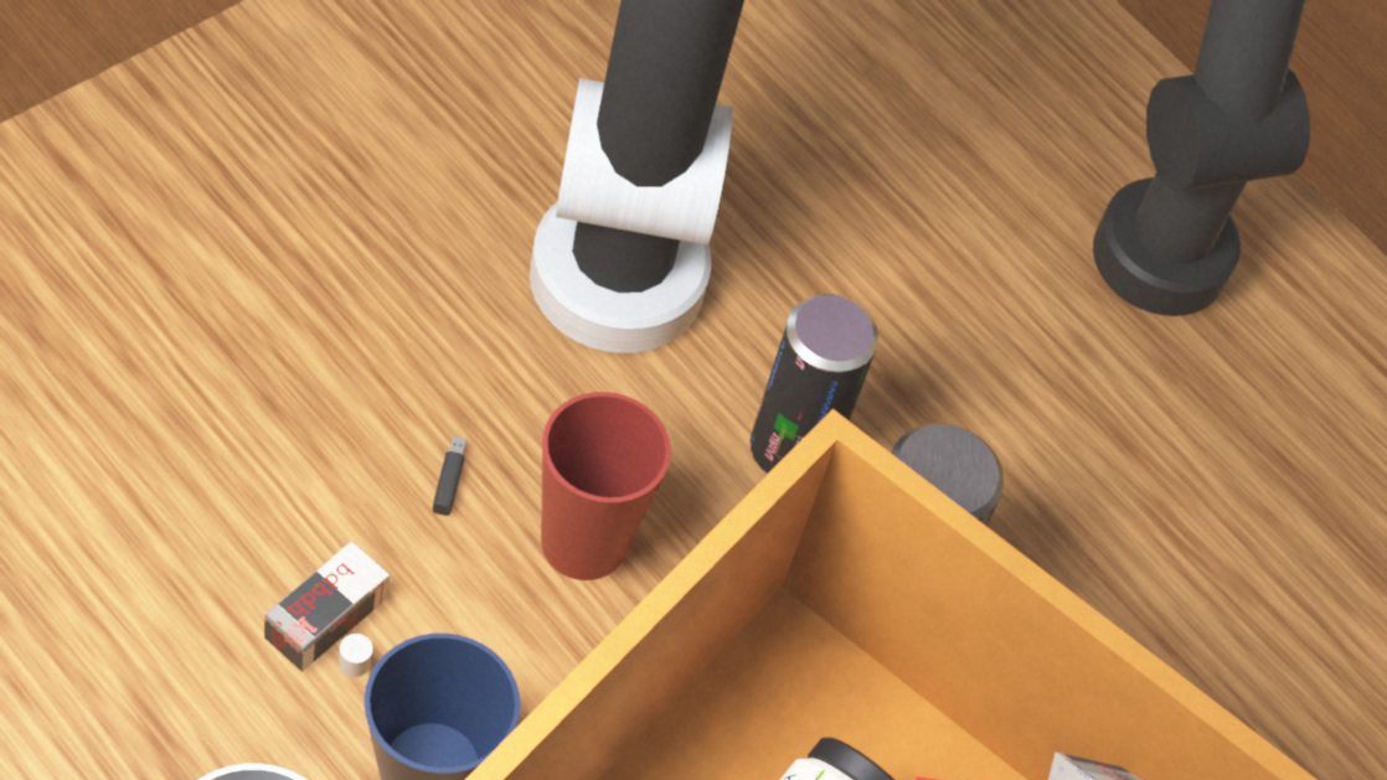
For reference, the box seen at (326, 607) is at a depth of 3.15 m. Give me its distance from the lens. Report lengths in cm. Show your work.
Distance = 315.0 cm, as given
So the depth is 315.0 cm.
